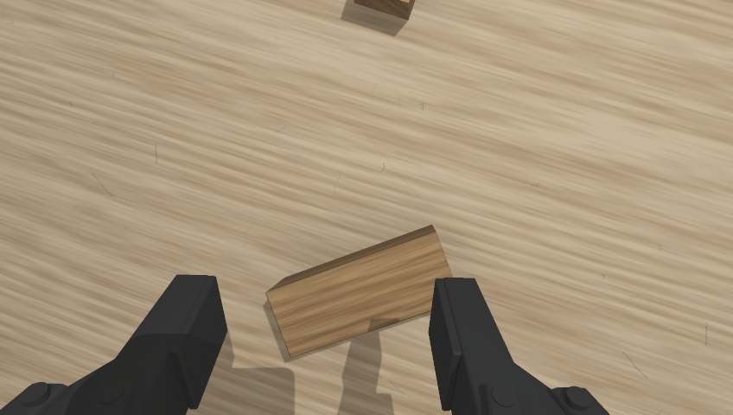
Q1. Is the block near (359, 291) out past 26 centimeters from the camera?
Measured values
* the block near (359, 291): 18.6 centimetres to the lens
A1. Nope

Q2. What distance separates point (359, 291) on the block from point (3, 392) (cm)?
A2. 24 centimeters

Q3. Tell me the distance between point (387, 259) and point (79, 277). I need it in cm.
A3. 18.7 centimeters

